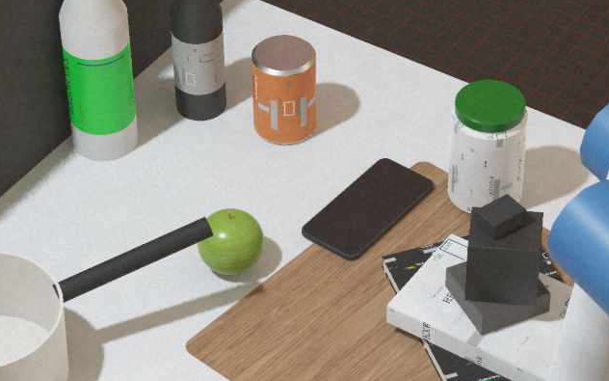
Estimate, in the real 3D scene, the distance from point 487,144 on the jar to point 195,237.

0.34 m.

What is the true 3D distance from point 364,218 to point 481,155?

0.15 m.

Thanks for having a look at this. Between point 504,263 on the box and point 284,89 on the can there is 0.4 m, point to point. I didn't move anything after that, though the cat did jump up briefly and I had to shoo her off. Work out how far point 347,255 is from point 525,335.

0.24 m.

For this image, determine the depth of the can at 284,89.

2.41 m.

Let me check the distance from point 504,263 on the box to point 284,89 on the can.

0.4 m.

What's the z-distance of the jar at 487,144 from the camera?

2.29 m.

